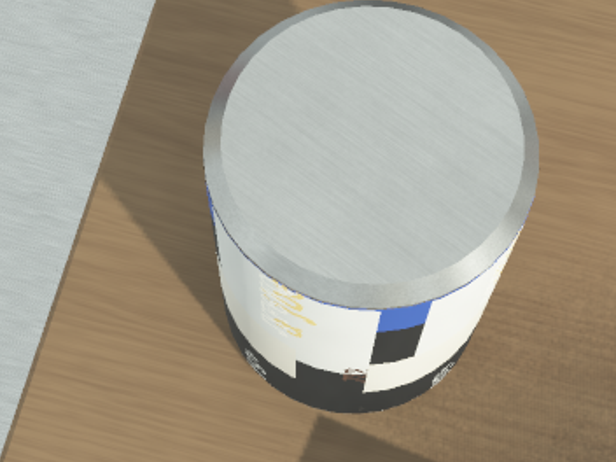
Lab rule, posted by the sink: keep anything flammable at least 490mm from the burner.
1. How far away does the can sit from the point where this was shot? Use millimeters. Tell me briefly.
The can sits about 289mm away.
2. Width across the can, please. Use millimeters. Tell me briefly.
Approximately 71mm.
